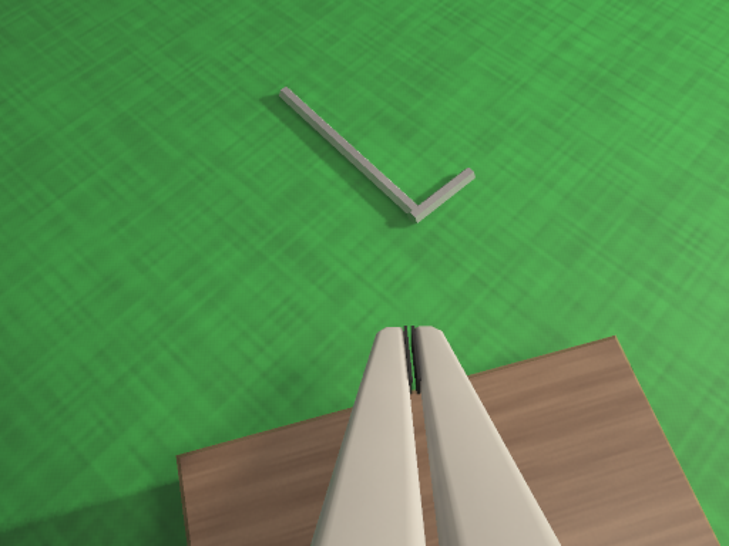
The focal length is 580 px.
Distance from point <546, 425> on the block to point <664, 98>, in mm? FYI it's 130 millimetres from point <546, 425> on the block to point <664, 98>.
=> 130
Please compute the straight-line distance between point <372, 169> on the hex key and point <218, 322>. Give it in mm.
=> 63
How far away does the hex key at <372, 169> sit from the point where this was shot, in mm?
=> 173
